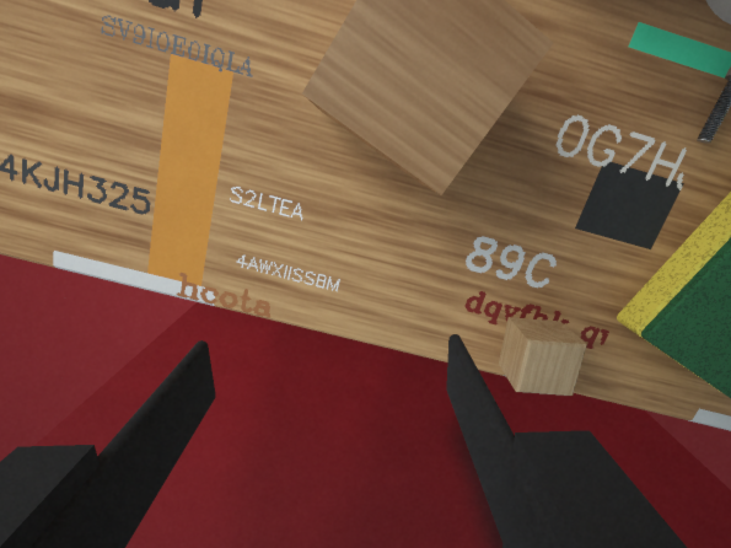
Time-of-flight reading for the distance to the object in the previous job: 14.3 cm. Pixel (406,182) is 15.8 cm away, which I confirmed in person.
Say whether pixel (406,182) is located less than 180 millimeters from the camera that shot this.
Yep.

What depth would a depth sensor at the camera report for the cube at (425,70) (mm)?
The depth is 102 millimeters.

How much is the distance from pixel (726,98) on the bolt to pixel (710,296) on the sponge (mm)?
I get 75 millimeters.

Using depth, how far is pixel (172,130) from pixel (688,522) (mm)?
I get 655 millimeters.

